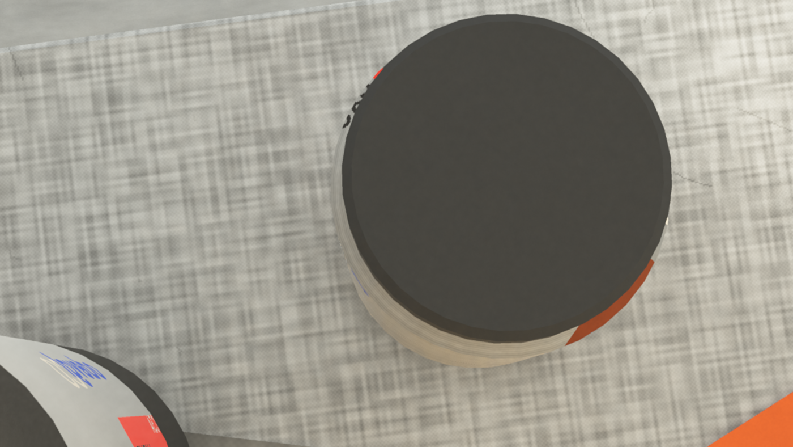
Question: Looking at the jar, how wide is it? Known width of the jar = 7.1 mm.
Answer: It looks closer to 7.1 cm, so I'd double-check that 7.1 mm.

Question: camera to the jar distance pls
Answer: 31.6 cm

